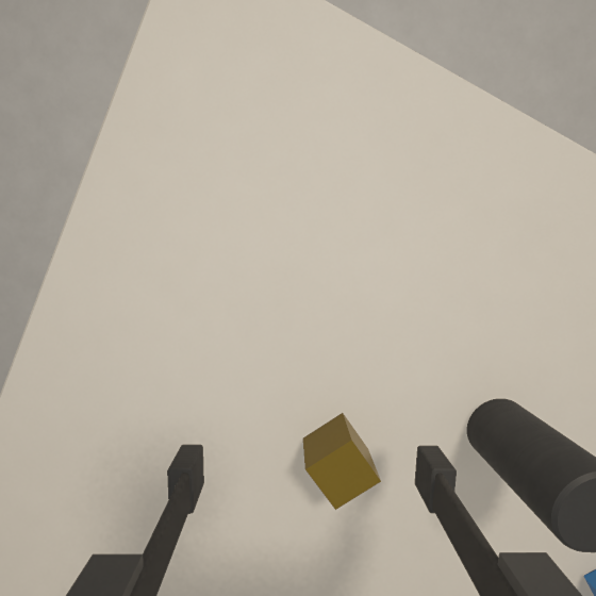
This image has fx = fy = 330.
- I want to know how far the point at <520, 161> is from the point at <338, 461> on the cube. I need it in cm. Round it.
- About 17 centimeters.
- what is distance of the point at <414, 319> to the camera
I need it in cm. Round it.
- About 18 centimeters.
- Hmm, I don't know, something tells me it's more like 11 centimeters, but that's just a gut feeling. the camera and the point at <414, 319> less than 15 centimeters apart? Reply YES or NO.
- NO.
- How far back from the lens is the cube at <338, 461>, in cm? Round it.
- About 16 centimeters.
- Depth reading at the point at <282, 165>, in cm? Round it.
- About 16 centimeters.
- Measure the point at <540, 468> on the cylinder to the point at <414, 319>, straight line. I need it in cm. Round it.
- About 8 centimeters.
